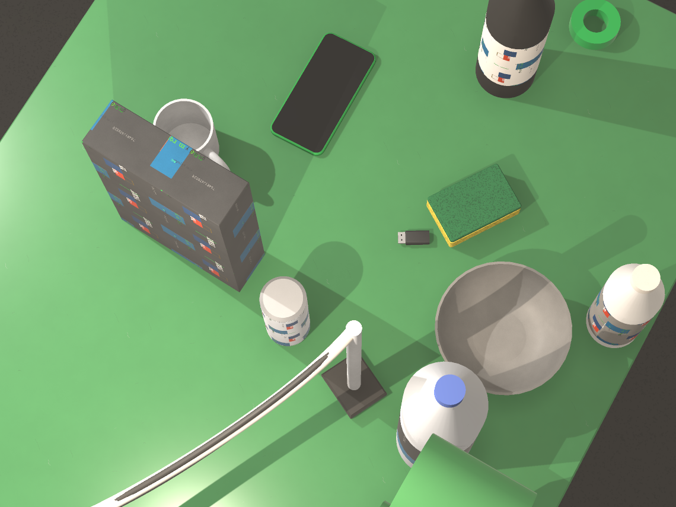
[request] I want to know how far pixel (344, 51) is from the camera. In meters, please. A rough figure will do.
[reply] 1.8 meters
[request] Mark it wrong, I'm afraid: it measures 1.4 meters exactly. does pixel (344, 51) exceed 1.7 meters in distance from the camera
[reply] no
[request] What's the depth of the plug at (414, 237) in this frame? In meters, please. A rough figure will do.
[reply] 1.3 meters
